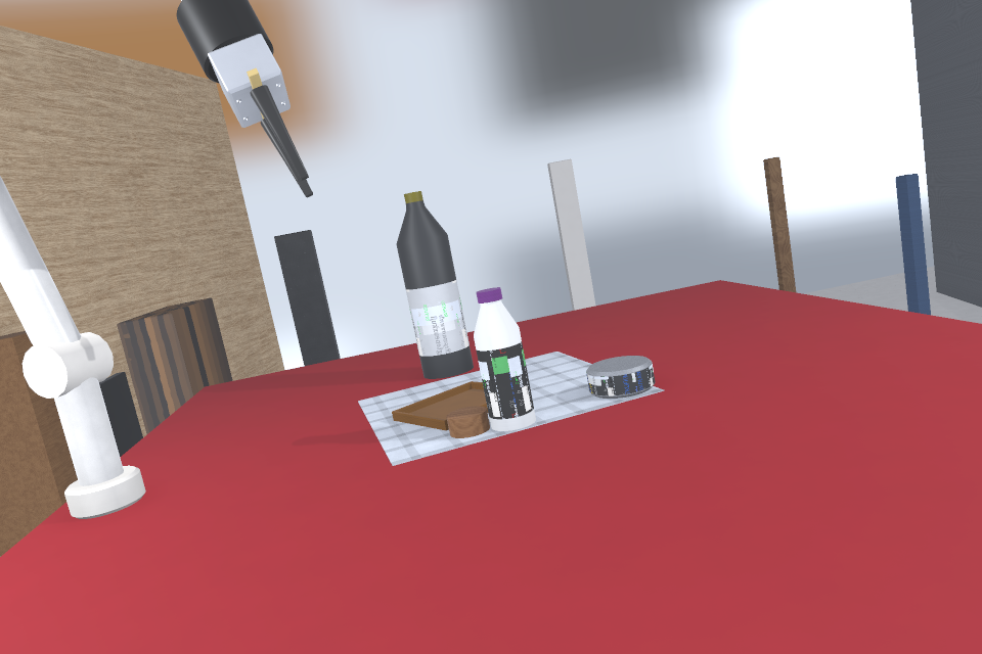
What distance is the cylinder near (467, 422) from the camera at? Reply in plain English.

Its depth is about 86.3 centimeters.

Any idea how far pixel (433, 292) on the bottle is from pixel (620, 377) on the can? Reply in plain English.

~40.7 centimeters

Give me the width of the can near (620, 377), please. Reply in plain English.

Maybe 8.2 centimeters.

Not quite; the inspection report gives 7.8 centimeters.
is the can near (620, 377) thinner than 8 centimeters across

yes

